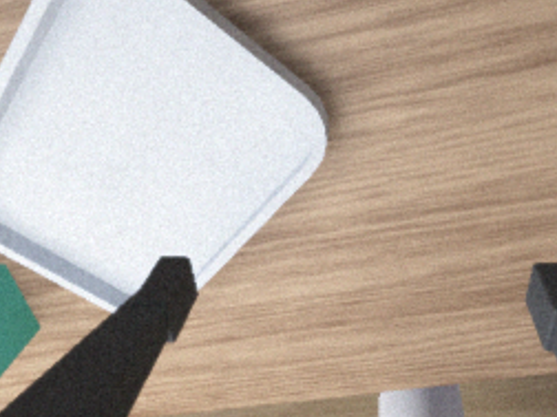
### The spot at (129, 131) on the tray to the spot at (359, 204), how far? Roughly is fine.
The distance is about 0.16 m.

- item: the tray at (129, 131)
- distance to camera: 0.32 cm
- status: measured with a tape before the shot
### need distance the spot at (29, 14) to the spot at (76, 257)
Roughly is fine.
0.19 m

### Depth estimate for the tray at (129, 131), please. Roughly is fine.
It looks closer to 0.32 m, so I'd double-check that 0.32 cm.

